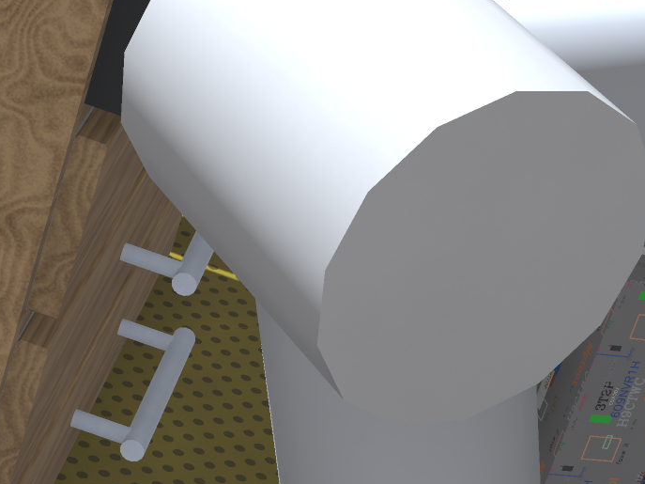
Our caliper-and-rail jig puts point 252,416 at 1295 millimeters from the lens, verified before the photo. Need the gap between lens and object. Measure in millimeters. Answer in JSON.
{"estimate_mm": 1295}
